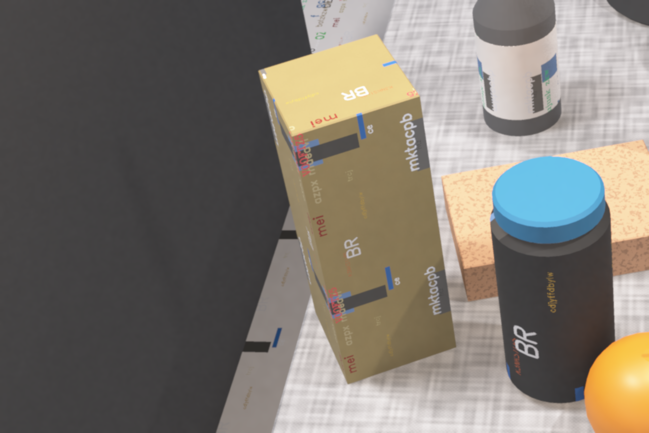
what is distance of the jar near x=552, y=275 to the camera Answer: In camera coordinates, the jar near x=552, y=275 has a depth of 685 mm.
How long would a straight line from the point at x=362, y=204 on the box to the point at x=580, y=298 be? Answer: The vector from the point at x=362, y=204 on the box to the point at x=580, y=298 has a length of 128 mm.
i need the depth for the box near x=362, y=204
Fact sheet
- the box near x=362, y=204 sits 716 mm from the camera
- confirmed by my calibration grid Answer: Seen from the camera, the box near x=362, y=204 lies at a depth of 716 mm.
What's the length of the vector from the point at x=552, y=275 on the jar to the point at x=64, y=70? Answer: The Euclidean distance from the point at x=552, y=275 on the jar to the point at x=64, y=70 measures 672 mm.
